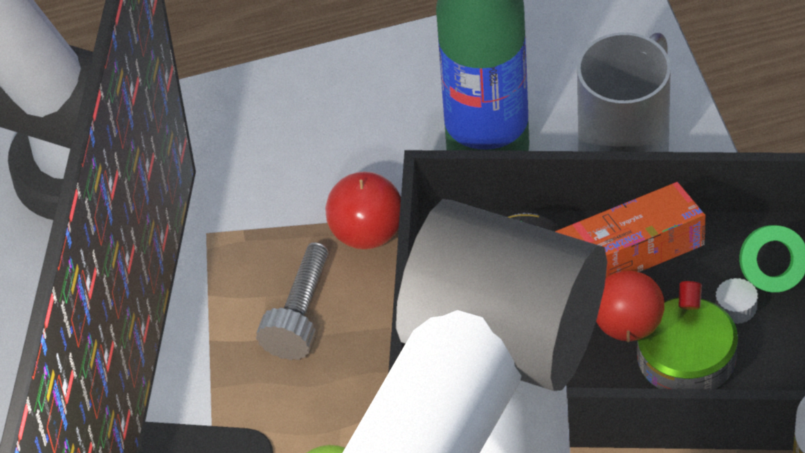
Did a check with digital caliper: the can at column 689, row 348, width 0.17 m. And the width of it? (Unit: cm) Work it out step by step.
True size = 17.0 cm, as given
No estimate is needed, so the answer is 17.0 cm.
